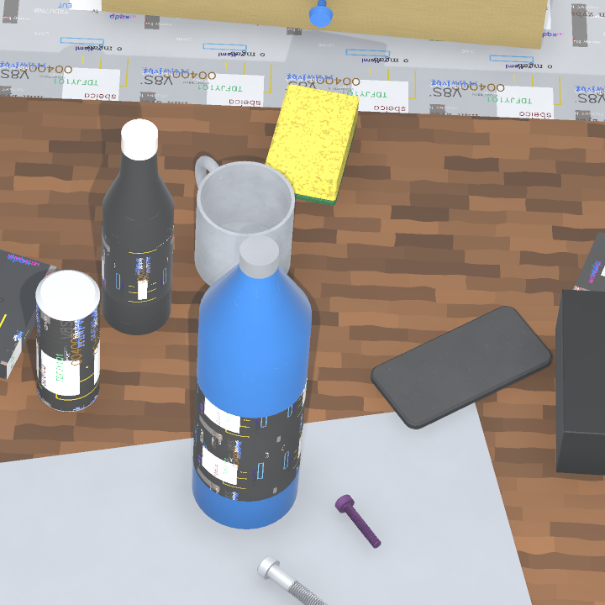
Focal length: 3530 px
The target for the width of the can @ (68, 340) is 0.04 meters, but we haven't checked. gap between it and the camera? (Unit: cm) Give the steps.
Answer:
True span ~ 5.2 cm
Opposite edges: (36, 340), (99, 340)
Apparent span = 99 - 36 = 63 px
Depth = focal length * true span / apparent span = 3530 * 5.2 / 63 = 291.4 cm
